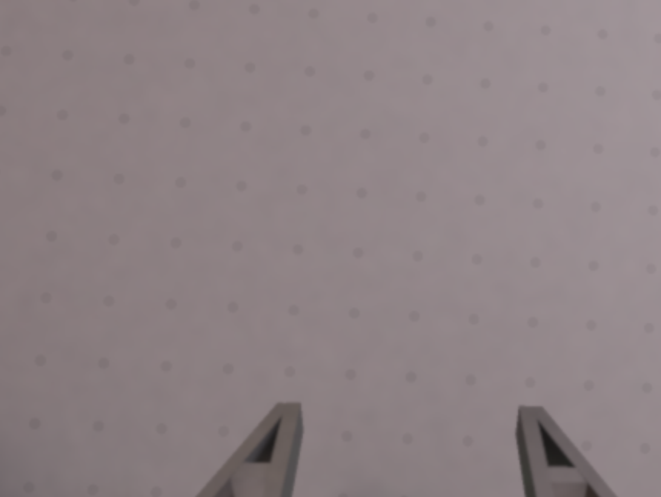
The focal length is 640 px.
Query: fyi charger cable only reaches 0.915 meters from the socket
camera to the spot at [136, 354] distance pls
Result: It's roughly 0.198 meters from the lens.
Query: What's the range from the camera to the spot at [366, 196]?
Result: Depth: 0.191 meters.
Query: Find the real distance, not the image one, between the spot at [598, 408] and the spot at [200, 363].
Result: Roughly 0.119 meters.
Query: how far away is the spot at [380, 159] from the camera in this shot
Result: Its depth is about 0.191 meters.
